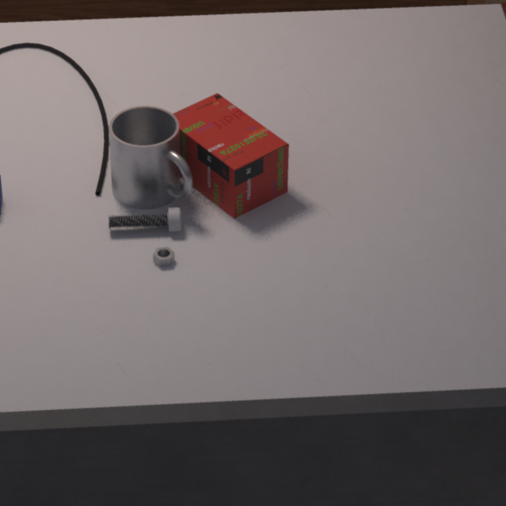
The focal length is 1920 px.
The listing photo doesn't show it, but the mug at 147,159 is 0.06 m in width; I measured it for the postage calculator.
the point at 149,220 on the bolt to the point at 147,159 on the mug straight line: 0.05 m
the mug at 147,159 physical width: 0.06 m
